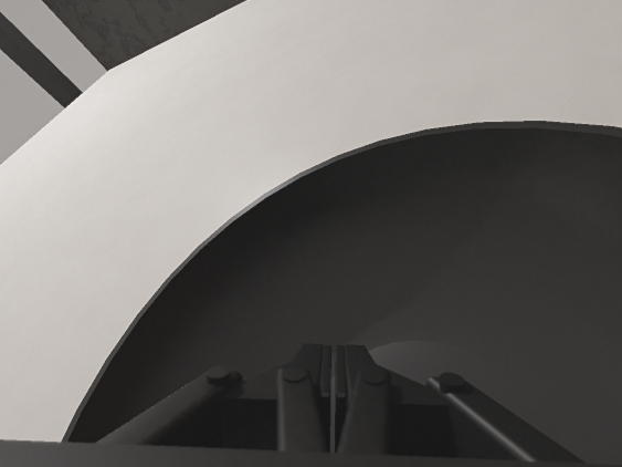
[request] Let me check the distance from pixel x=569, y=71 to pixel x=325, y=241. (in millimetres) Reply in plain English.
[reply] The segment joining pixel x=569, y=71 and pixel x=325, y=241 has a length of 143 millimetres.
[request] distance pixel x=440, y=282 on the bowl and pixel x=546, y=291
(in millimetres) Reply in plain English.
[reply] Taking depth into account, pixel x=440, y=282 on the bowl and pixel x=546, y=291 are 31 millimetres apart.
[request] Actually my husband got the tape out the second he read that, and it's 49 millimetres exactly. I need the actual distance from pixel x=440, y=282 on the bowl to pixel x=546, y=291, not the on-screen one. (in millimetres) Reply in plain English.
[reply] From pixel x=440, y=282 on the bowl to pixel x=546, y=291 it is 49 millimetres.
